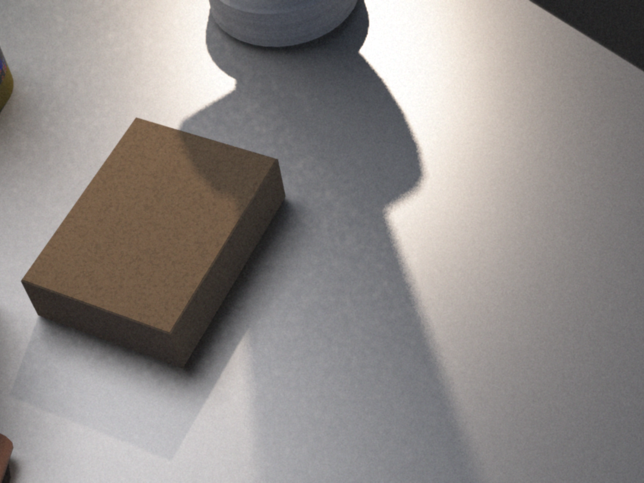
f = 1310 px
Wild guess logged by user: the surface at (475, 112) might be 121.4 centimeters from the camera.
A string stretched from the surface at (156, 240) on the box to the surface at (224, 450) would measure 11.6 centimeters.
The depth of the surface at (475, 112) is 75 centimeters.
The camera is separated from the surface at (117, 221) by 68.6 centimeters.
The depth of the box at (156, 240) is 67.6 centimeters.
